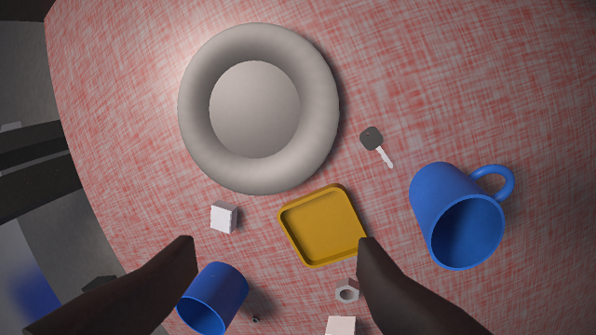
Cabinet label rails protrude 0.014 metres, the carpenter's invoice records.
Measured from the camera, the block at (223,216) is 0.335 metres away.
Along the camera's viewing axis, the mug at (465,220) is 0.25 metres out.
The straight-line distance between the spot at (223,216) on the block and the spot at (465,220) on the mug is 0.293 metres.
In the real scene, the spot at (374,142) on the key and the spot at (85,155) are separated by 0.525 metres, point to point.
